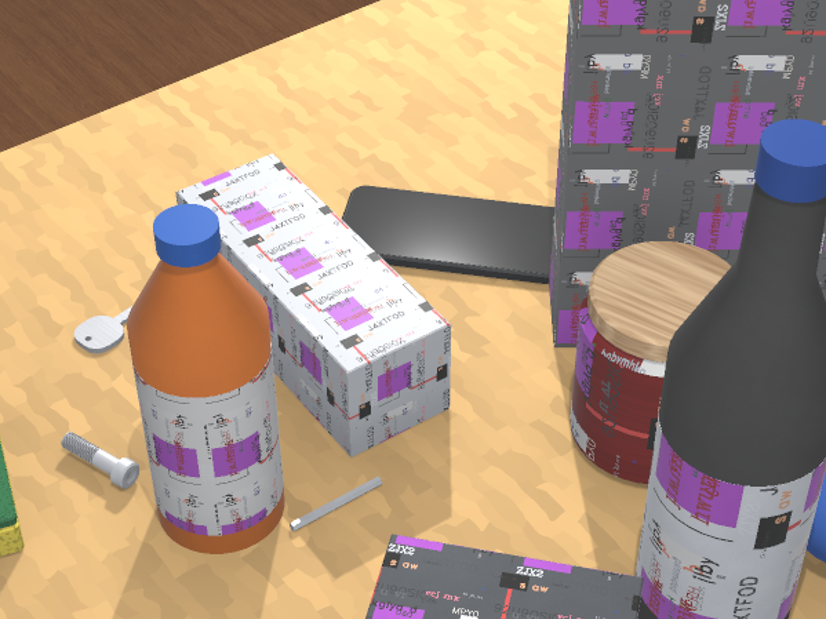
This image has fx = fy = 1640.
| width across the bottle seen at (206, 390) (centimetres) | 6.5 |
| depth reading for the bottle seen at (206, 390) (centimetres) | 77.4 |
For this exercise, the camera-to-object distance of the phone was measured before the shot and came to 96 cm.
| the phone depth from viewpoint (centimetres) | 96 |
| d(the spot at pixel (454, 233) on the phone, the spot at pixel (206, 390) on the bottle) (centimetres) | 28 |
